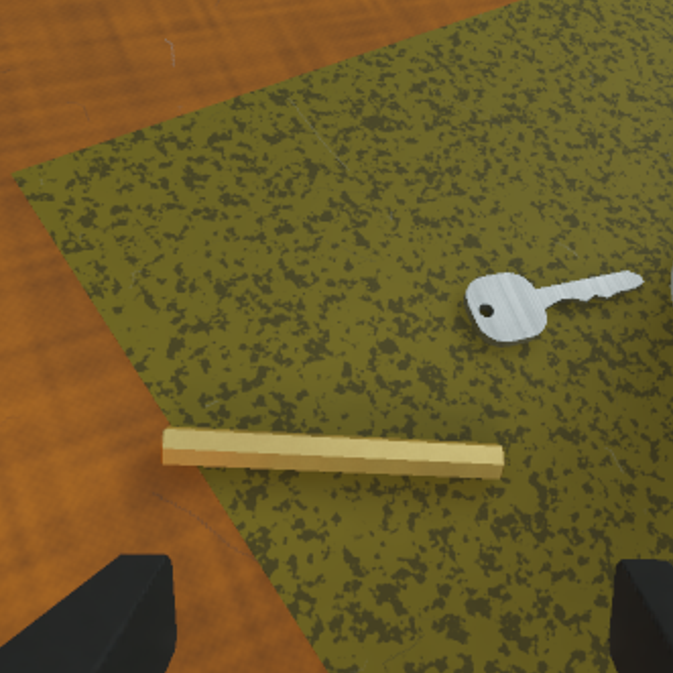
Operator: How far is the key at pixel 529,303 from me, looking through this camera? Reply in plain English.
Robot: The camera sees the key at pixel 529,303 at a depth of 18 cm.
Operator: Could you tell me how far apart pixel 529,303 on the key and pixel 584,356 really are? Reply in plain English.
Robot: The straight-line distance between pixel 529,303 on the key and pixel 584,356 is 1.9 cm.
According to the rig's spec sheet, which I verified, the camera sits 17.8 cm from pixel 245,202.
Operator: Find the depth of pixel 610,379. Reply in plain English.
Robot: The camera sees pixel 610,379 at a depth of 16.6 cm.
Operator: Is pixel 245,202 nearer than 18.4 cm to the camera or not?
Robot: yep
